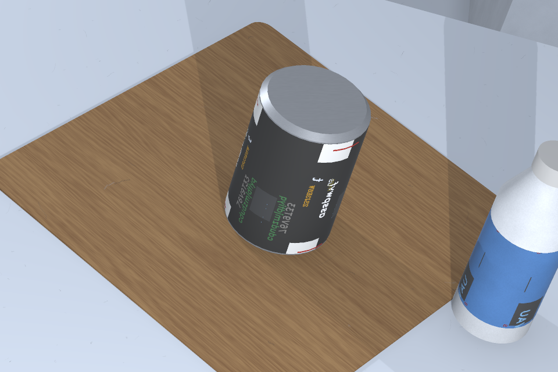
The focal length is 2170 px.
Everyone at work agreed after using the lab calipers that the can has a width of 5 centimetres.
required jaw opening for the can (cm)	5
